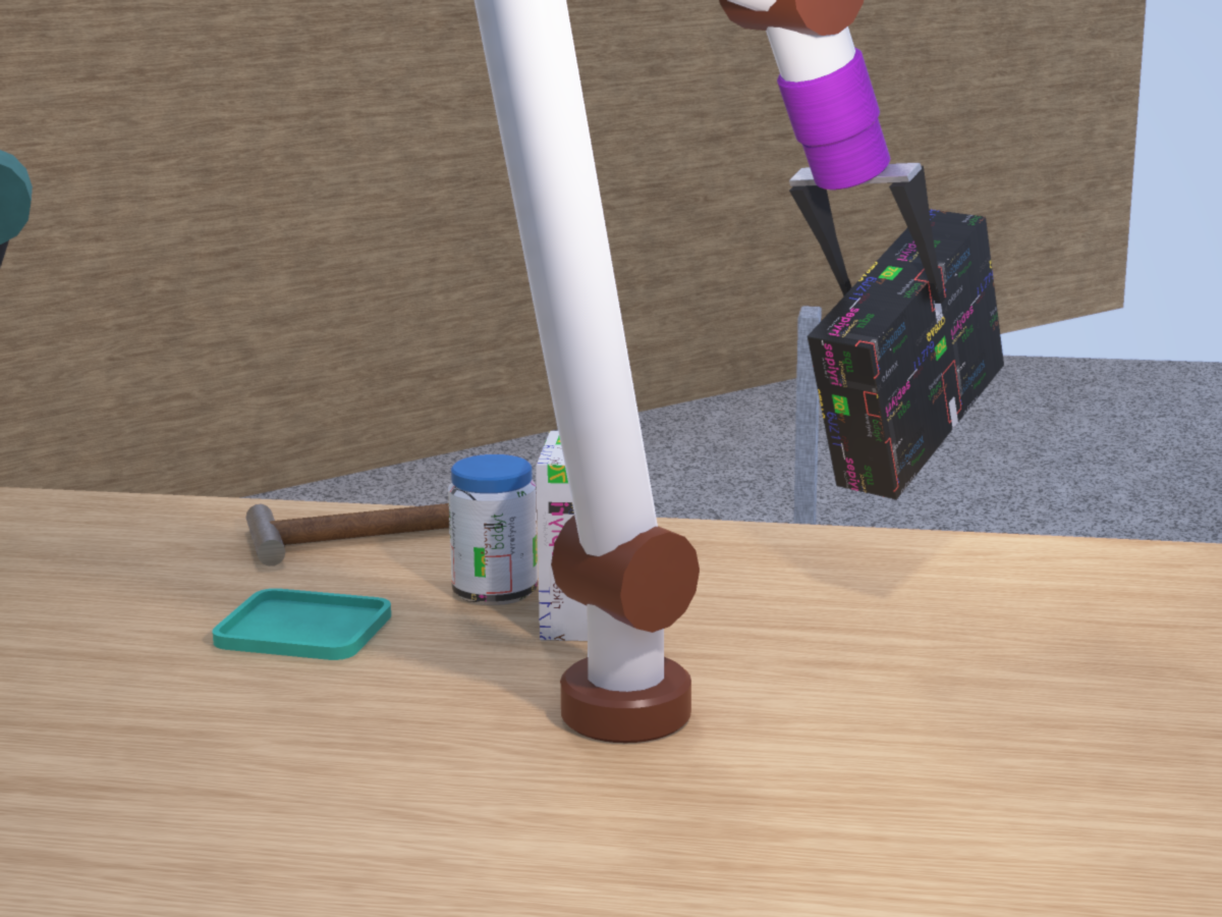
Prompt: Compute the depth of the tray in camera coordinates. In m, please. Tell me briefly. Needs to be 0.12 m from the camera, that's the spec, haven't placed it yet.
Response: Relative to the camera, the tray sits at a depth of 1.67 m.

